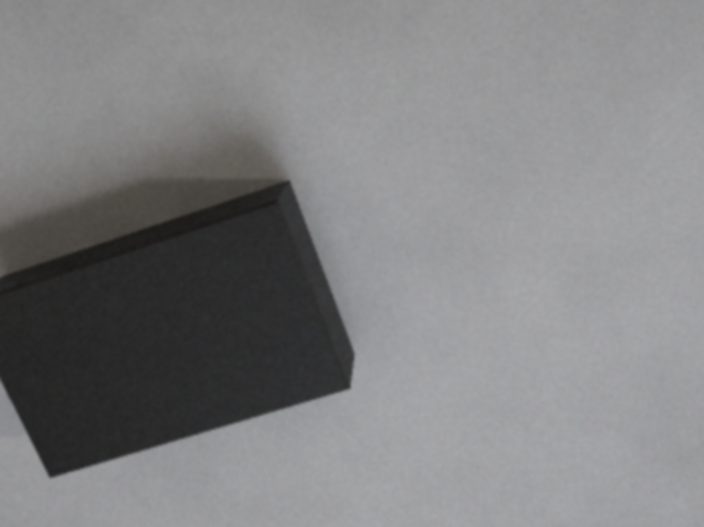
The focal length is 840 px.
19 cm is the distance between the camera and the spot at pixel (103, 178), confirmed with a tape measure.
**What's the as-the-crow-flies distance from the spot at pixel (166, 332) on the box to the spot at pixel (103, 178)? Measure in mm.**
Approximately 40 mm

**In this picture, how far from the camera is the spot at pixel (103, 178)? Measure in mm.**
190 mm

